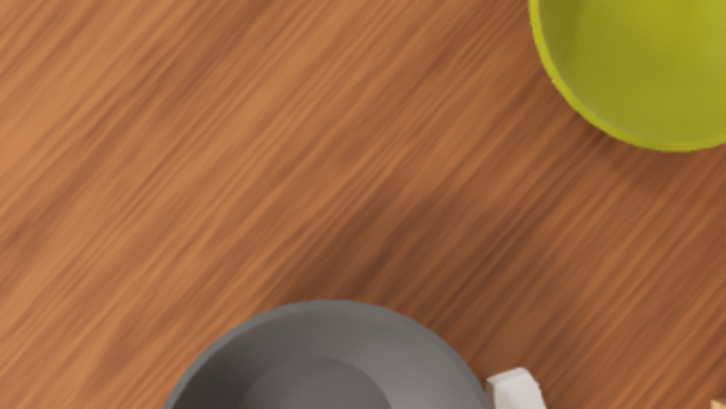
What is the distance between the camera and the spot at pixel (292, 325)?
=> Approximately 22.9 cm.
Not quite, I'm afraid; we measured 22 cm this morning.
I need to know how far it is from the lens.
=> 22 cm.
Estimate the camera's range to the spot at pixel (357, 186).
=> Approximately 24.1 cm.
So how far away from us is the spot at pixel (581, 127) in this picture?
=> Approximately 25.8 cm.
